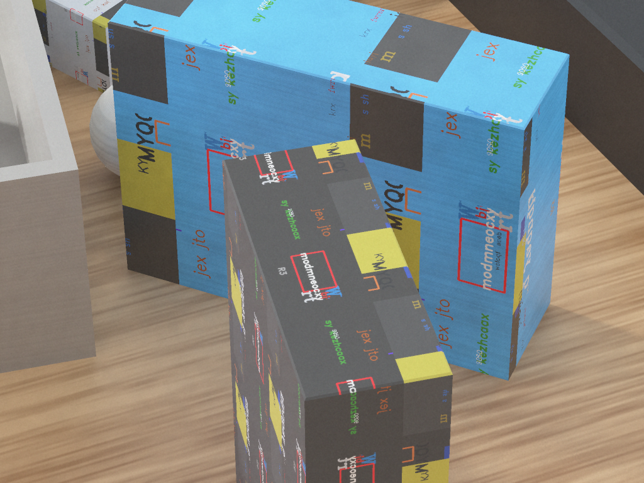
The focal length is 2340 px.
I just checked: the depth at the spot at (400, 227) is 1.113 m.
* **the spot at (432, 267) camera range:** 1.121 m
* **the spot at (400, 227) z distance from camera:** 1.113 m
